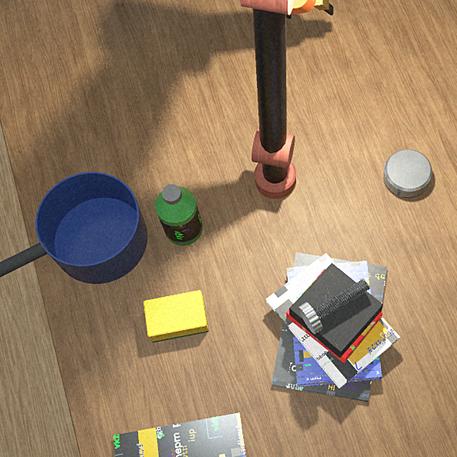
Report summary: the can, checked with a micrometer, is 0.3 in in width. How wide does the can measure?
I think there's been a mix-up: it looks like 0.3 ft, not 0.3 in.

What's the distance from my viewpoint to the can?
4.7 ft.

